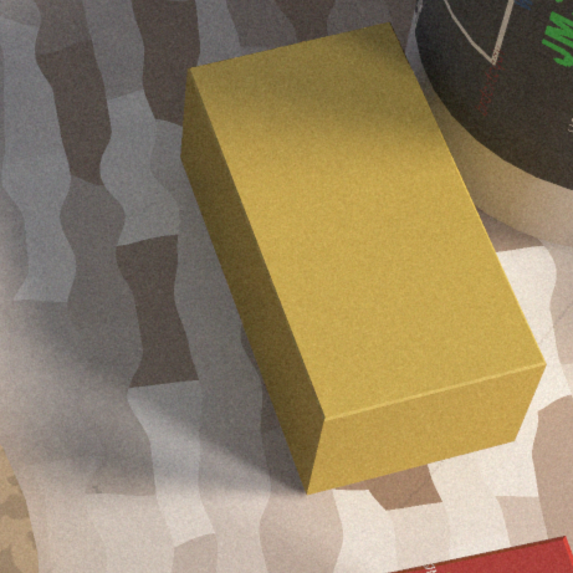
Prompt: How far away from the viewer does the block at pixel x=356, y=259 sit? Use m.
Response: Roughly 0.29 m.

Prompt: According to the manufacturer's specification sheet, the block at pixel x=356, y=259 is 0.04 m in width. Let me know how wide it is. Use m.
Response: 0.04 m.

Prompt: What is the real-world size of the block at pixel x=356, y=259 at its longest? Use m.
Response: Roughly 0.07 m.

